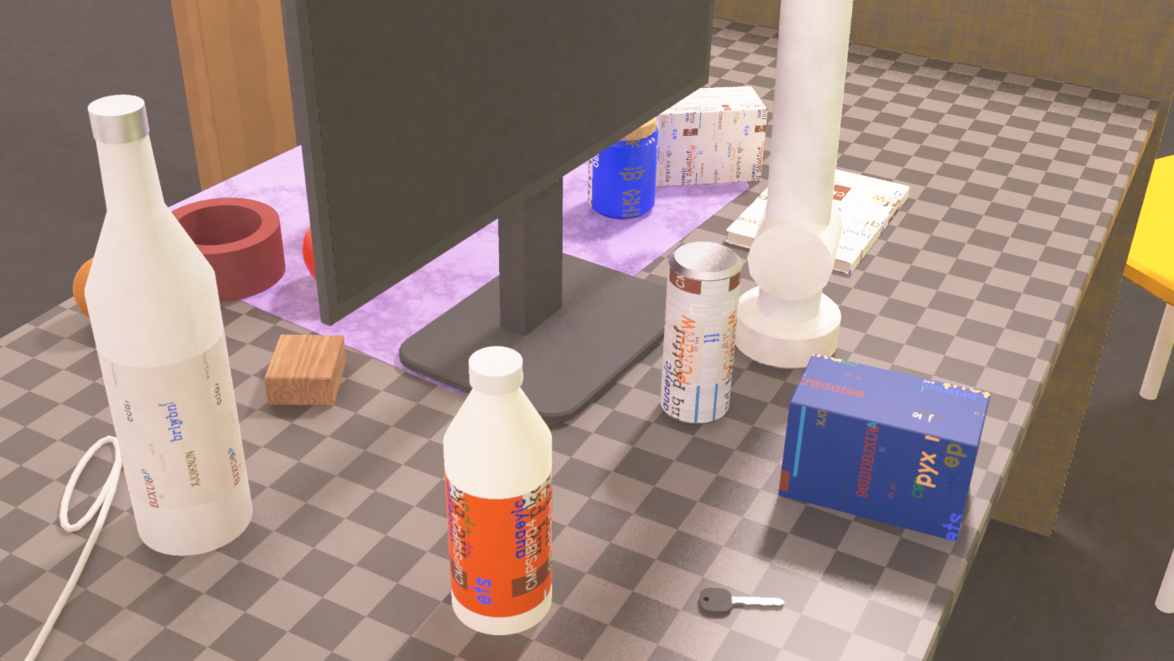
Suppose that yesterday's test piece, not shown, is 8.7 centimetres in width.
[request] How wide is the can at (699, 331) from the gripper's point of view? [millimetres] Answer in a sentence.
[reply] The width across the can at (699, 331) works out to 51 mm.
